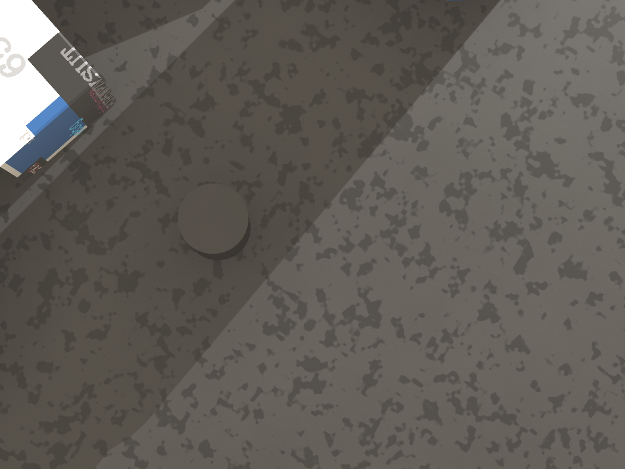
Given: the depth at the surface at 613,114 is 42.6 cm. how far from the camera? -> Along the camera's viewing axis, the surface at 613,114 is 42.6 cm out.
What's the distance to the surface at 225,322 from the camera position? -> The distance between the lens and the surface at 225,322 is 41.5 cm.
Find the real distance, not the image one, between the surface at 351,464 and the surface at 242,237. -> In the real scene, the surface at 351,464 and the surface at 242,237 are separated by 9.4 cm, point to point.
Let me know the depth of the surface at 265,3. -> The surface at 265,3 sits 42.6 cm from the camera.
